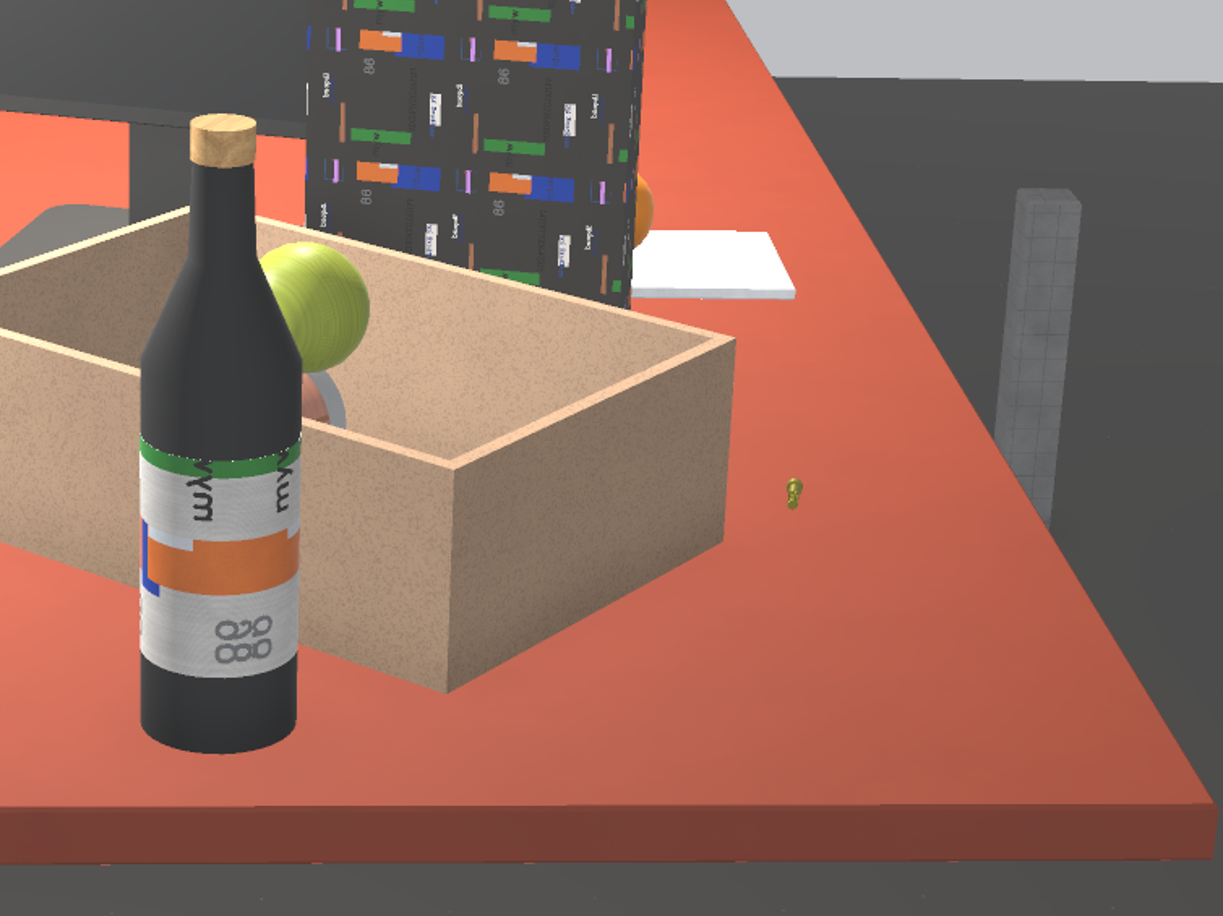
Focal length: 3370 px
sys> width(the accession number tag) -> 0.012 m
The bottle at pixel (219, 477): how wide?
~0.07 m

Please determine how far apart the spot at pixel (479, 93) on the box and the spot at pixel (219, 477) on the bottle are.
~0.47 m

